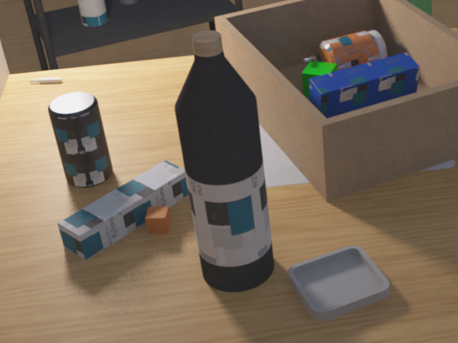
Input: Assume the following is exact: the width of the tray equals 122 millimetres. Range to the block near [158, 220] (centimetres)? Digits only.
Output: 129.3
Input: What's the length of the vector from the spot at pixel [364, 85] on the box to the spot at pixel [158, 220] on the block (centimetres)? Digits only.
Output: 42.5
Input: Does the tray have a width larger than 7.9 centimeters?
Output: yes
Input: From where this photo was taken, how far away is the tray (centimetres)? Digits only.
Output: 119.4
